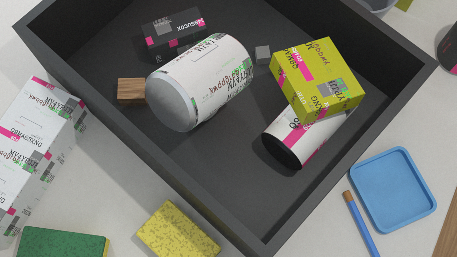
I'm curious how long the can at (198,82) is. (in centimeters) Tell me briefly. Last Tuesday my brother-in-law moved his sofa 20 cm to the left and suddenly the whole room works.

Approximately 12.6 cm.

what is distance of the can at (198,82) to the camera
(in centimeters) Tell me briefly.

Its depth is about 55.1 cm.

